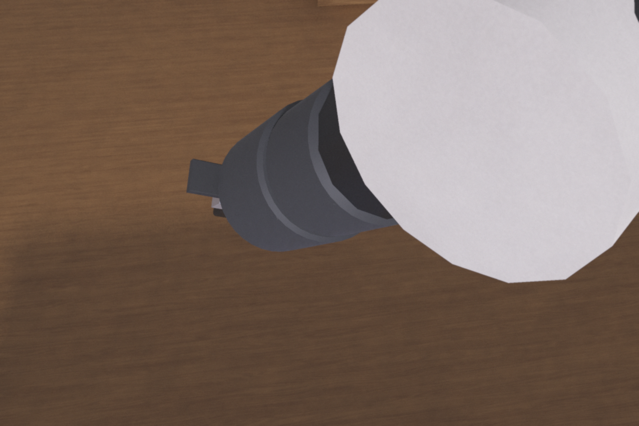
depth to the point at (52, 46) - 222.1 cm
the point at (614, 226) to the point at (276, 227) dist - 15.1 cm
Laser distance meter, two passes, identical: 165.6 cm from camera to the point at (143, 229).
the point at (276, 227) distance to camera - 23.6 cm
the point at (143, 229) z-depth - 165.6 cm
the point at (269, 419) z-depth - 131 cm
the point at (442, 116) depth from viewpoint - 11.8 cm
